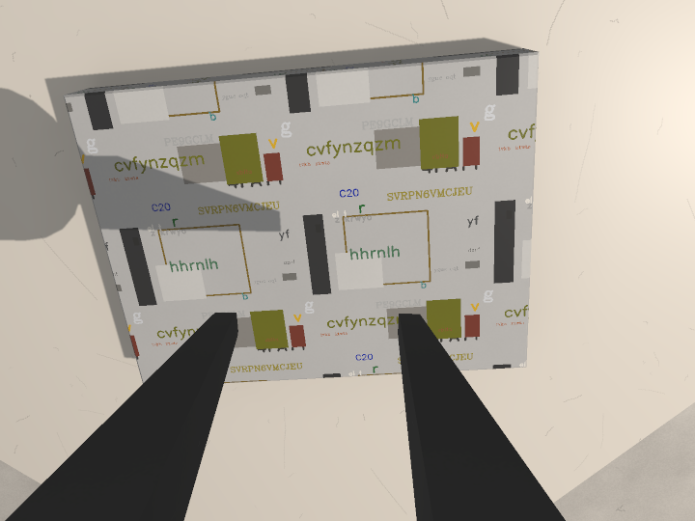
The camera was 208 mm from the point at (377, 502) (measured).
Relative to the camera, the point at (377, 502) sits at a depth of 208 mm.
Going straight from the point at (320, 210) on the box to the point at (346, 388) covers 68 mm.
